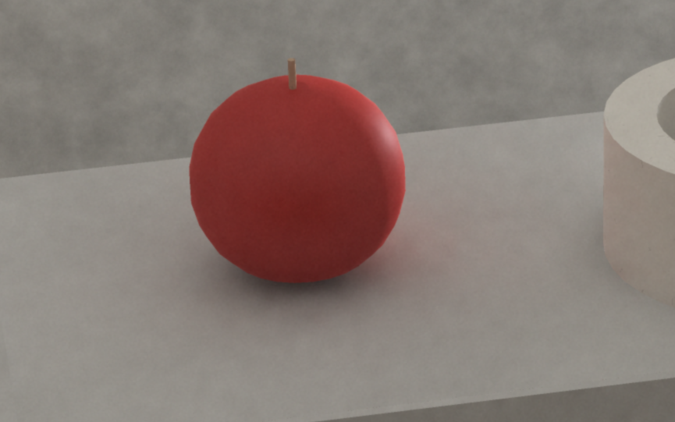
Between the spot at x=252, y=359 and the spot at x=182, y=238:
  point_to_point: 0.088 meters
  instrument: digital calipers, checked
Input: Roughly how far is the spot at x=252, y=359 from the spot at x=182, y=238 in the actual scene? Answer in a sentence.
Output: The answer is 0.088 meters.
